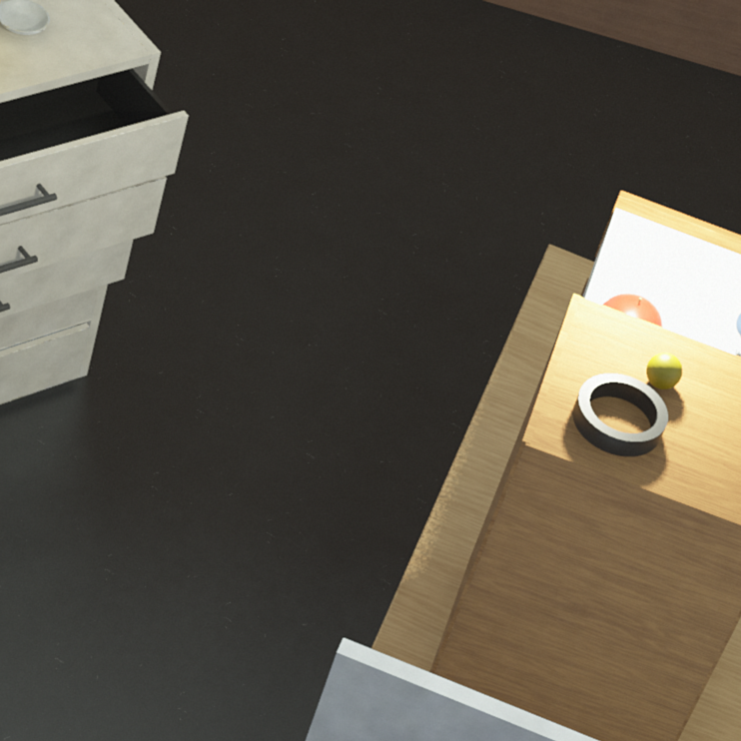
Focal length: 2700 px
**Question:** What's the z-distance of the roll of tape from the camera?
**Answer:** 2.83 metres

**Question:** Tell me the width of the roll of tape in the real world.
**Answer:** 0.1 metres

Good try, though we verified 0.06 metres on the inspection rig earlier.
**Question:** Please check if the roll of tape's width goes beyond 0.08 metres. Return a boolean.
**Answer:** false

